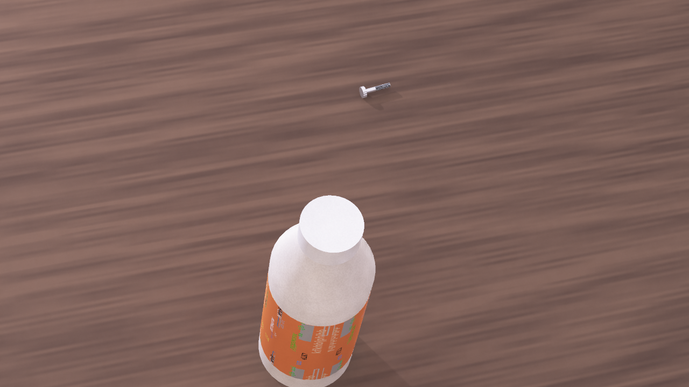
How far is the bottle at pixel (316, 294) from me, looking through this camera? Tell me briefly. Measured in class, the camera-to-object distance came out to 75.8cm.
It's 75.8cm away.
